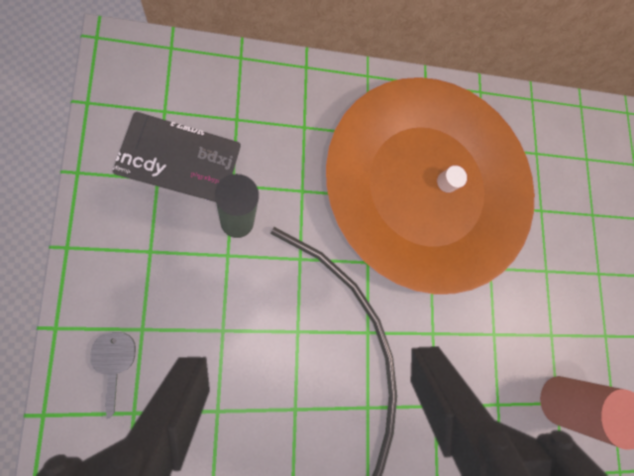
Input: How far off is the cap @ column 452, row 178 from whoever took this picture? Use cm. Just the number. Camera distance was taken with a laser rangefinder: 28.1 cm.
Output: 28.1
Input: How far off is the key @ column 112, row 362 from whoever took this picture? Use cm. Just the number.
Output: 23.1
